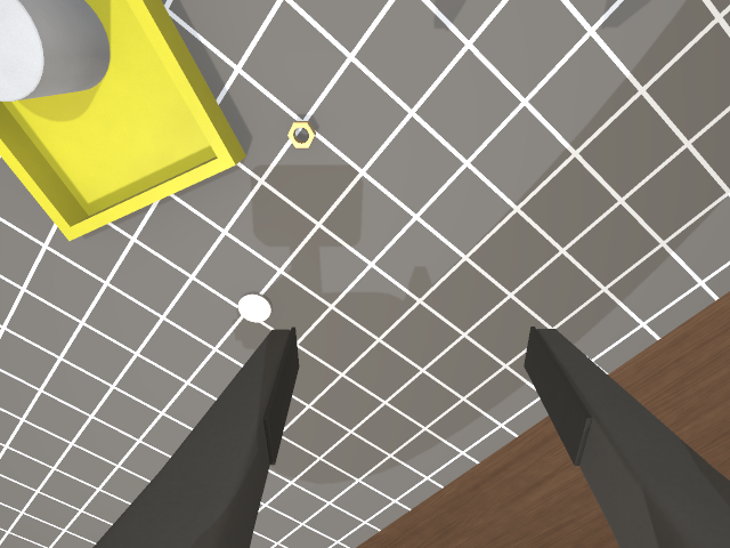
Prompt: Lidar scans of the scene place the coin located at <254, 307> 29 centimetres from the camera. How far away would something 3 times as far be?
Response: That comes to 87 centimetres.

